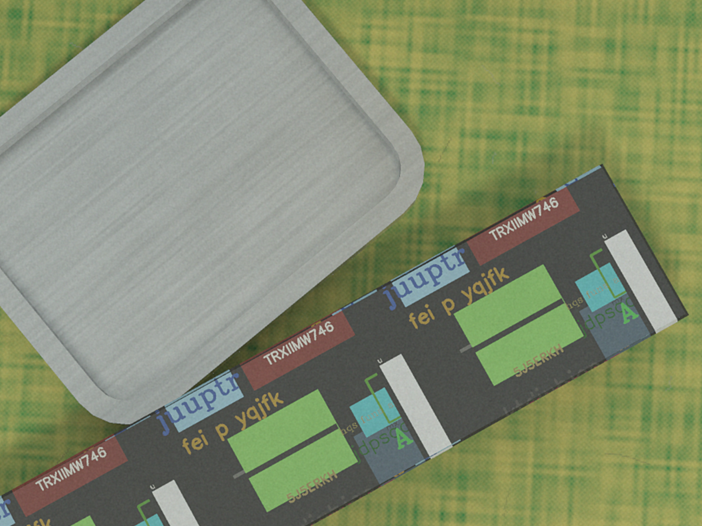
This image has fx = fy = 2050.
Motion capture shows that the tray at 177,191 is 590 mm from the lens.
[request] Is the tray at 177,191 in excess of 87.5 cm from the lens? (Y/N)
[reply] N
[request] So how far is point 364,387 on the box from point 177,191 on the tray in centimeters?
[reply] 8.5
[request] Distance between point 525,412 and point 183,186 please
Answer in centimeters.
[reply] 11.8
